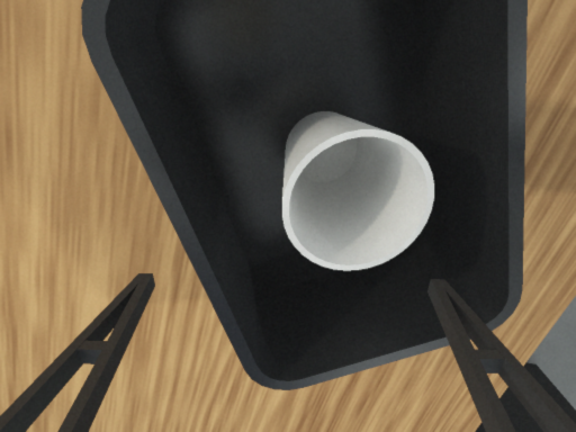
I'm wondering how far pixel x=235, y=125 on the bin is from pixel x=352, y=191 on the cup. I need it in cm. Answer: 8.2 centimetres
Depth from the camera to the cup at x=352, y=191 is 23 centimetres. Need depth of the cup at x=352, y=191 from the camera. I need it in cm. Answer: 23 centimetres
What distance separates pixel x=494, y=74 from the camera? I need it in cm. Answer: 15.8 centimetres
